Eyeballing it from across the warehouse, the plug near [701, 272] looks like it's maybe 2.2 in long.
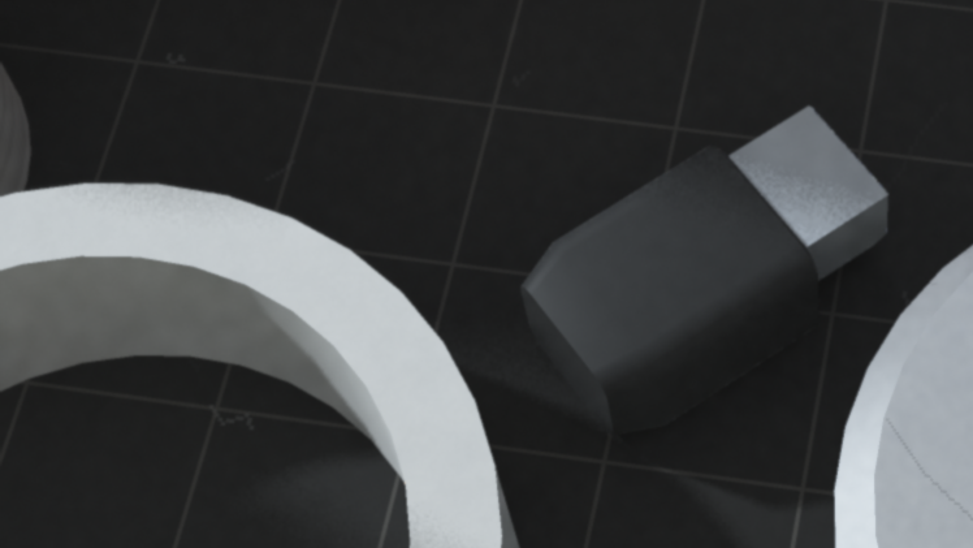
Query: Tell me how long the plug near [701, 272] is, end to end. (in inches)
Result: 1.7
